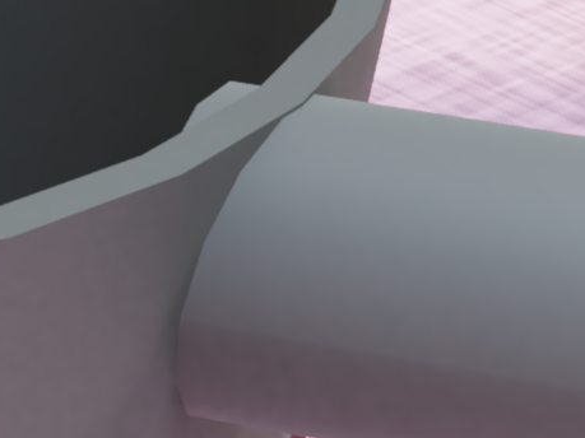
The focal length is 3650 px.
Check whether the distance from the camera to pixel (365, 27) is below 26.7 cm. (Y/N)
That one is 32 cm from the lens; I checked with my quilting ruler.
N
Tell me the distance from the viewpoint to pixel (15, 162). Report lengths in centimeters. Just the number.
43.5
